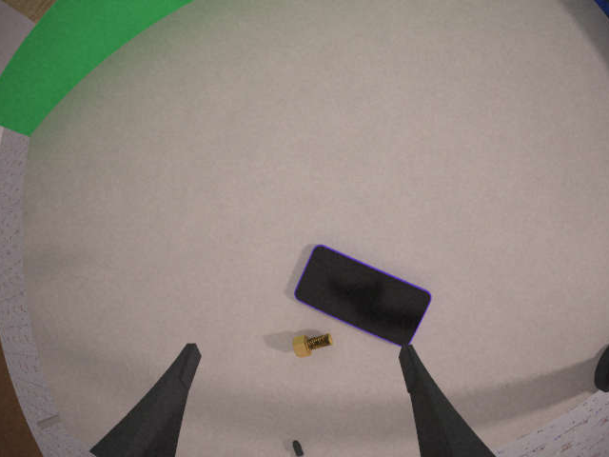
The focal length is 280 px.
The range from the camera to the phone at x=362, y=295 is 31.9 cm.
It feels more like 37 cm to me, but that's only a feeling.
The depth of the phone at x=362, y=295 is 31.9 cm.
